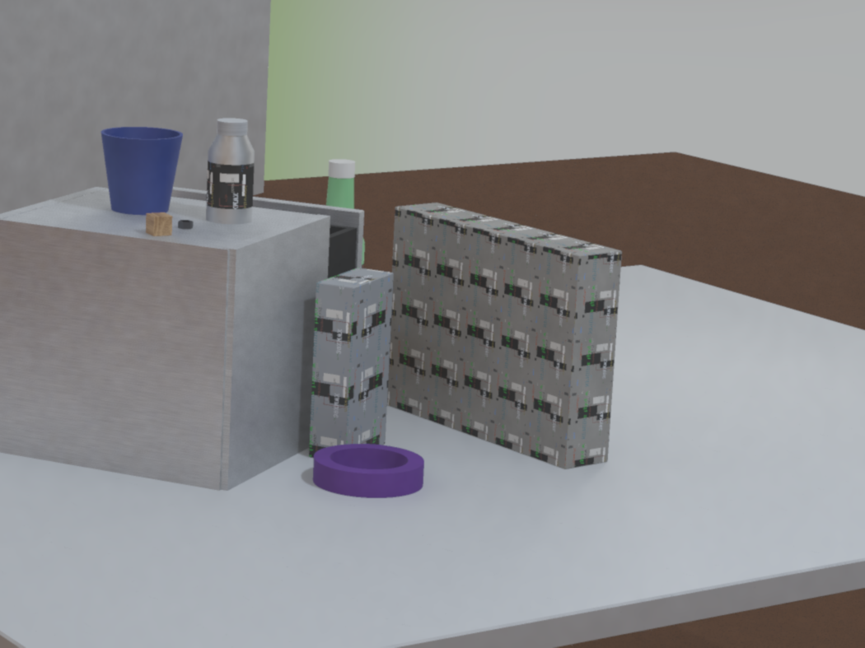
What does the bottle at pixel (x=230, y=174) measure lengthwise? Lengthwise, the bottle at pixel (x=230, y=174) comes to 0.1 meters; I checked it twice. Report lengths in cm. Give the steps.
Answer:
Physical size = 10.0 cm (from the question)
No estimate is needed, so the answer is 10.0 cm.
